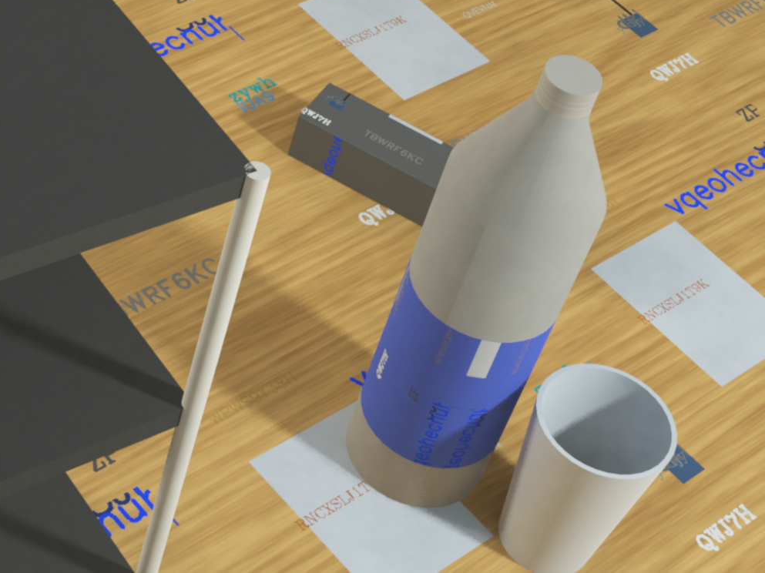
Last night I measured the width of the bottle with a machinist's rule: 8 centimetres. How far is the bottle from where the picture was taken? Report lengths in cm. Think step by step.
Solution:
Actual size ≈ 8.0 cm, as given
Opposite edges: (415, 245), (559, 313)
Size in pixels = √((559 − 415)² + (313 − 245)²) = 159 px
Focal length ≈ 1890 px
Depth = focal length × actual size / size in pixels = 1890 × 8.0 / 159 = 95.1 cm
